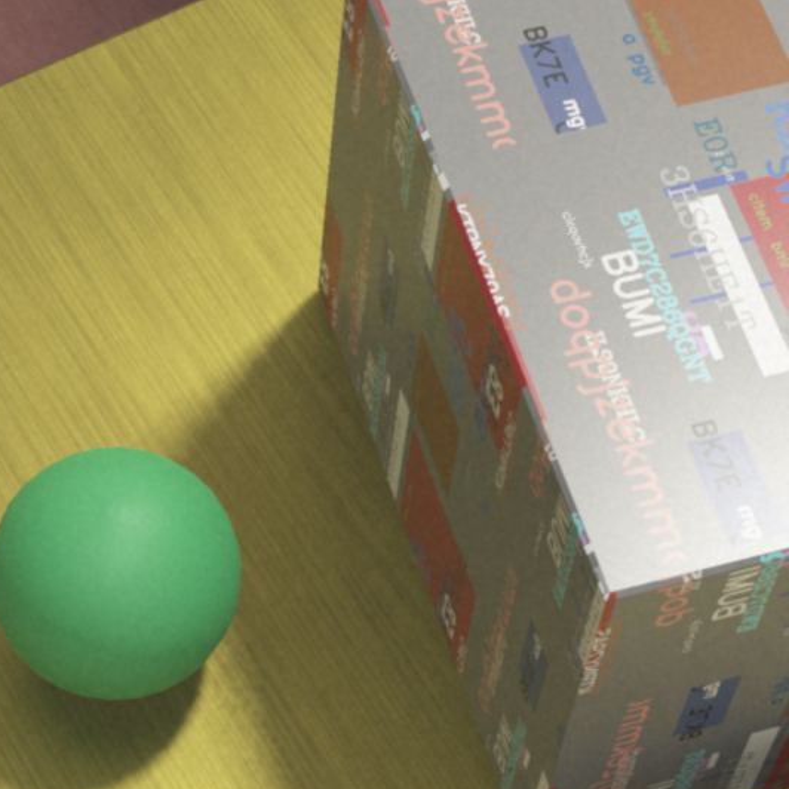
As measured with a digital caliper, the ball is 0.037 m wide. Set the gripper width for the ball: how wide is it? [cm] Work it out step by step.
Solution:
True size = 3.7 cm, as given
So the width is 3.7 cm.
